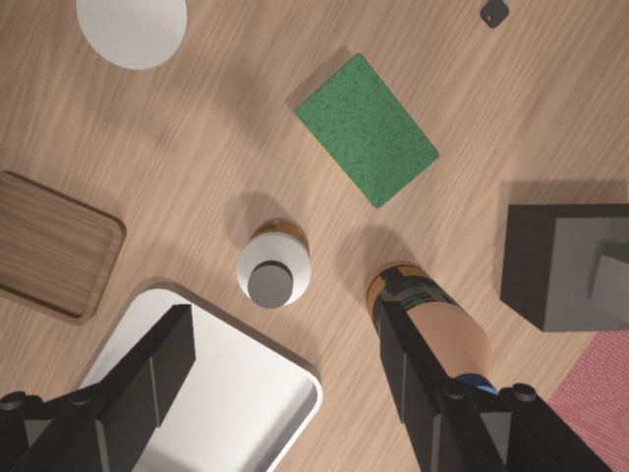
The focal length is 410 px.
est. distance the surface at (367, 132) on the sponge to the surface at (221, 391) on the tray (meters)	0.286
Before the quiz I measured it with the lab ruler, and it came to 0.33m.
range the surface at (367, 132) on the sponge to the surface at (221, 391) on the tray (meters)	0.33
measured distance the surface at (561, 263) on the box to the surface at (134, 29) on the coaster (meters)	0.45
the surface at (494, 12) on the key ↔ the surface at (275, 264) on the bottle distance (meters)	0.325
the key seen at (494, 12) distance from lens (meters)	0.395
